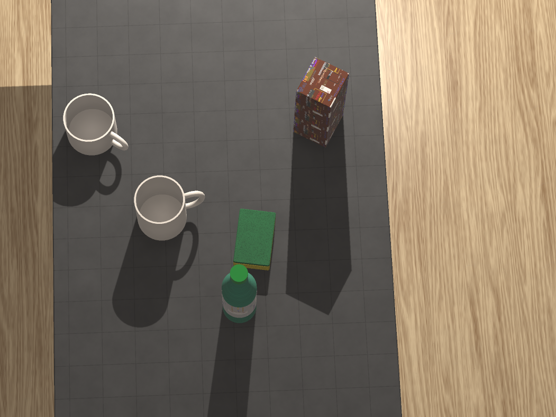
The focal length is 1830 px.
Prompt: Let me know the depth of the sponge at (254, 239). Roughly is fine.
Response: It's 3.3m away.

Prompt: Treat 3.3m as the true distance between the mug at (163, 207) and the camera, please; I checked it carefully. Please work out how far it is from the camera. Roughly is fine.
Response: Depth: 3.3m.

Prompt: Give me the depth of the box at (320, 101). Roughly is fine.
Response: 3.1m.

